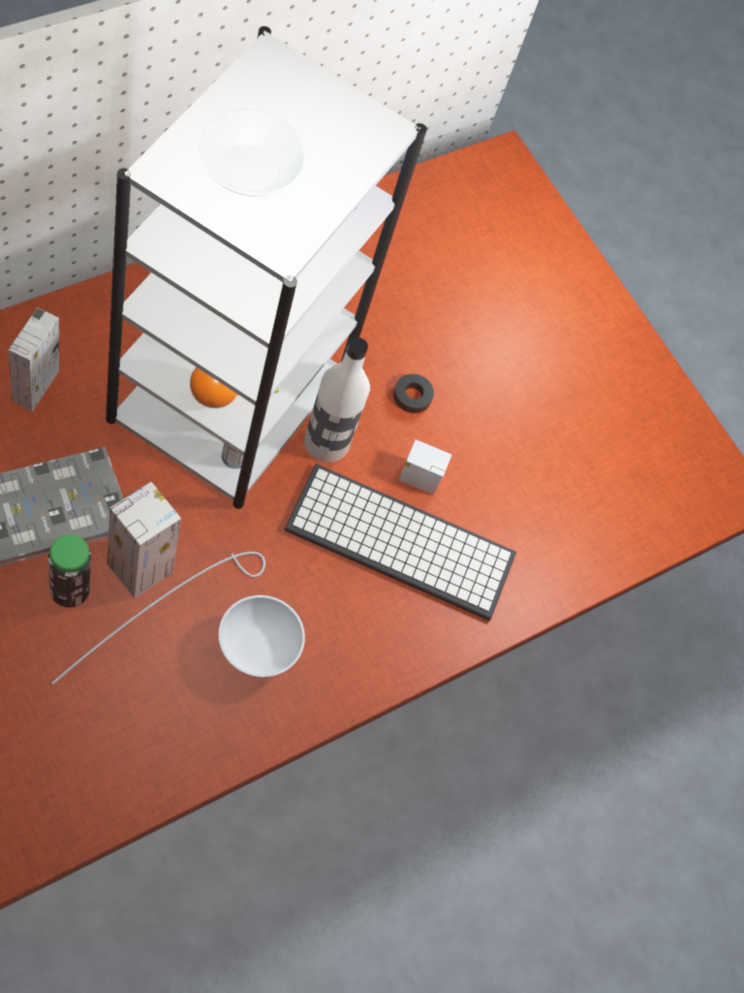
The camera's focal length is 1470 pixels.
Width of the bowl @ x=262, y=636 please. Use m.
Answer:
Roughly 0.13 meters.
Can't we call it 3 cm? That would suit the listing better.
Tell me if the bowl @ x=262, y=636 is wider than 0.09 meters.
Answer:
Yes
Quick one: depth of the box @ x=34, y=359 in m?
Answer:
It's 2.24 meters away.
